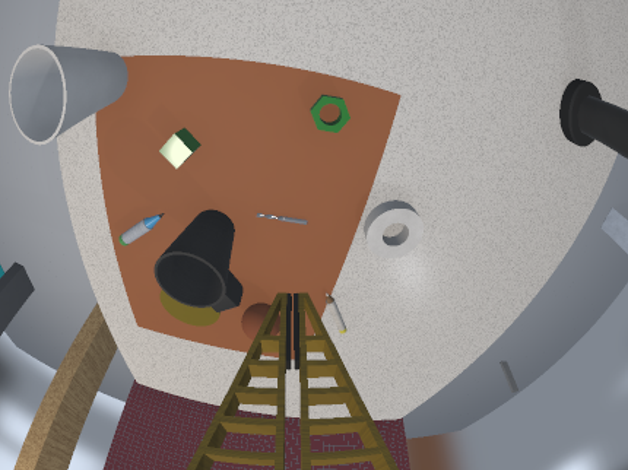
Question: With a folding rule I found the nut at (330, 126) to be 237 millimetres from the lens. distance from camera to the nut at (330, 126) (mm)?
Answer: 237 millimetres.

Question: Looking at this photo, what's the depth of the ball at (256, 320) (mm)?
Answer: About 347 millimetres.

